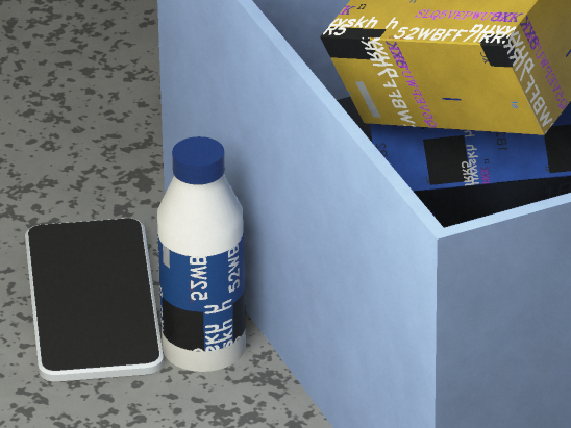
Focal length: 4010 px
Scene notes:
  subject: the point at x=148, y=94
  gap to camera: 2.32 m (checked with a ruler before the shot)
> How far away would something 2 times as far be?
Going by the figure you gave, it's 4.64 m.
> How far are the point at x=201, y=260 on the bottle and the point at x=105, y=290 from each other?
Straight line: 0.11 m.
